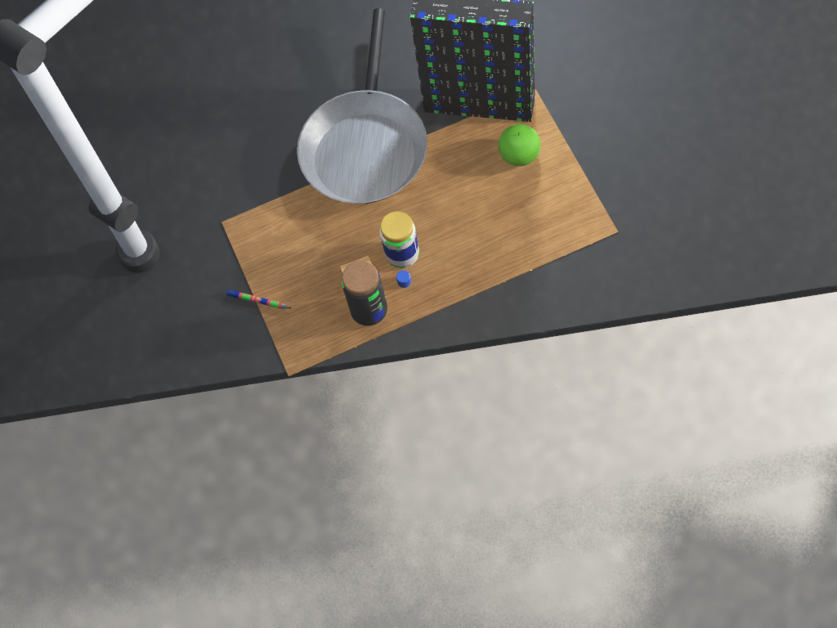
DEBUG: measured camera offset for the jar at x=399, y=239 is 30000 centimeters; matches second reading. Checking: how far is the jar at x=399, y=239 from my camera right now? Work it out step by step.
30000 centimeters can't be right, so I'll go by the picture.
Real size ≈ 6.1 cm
Endpoints: (381, 242), (416, 236)
Apparent size = √((416 − 381)² + (242 − 236)²) = 36 px
Focal length ≈ 1420 px
Depth = focal length × real size ÷ apparent size = 1420 × 6.1 ÷ 36 = 240.6 cm
